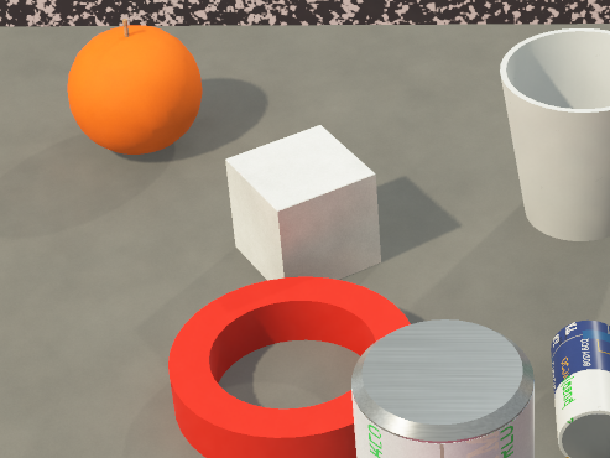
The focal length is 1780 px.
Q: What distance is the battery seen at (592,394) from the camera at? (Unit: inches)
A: 29.7 inches
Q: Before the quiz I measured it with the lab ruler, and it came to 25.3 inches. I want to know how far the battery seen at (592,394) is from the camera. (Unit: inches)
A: 25.3 inches
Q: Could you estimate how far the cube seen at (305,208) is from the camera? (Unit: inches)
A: 28.6 inches
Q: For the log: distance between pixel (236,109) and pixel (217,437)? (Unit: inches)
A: 9.9 inches
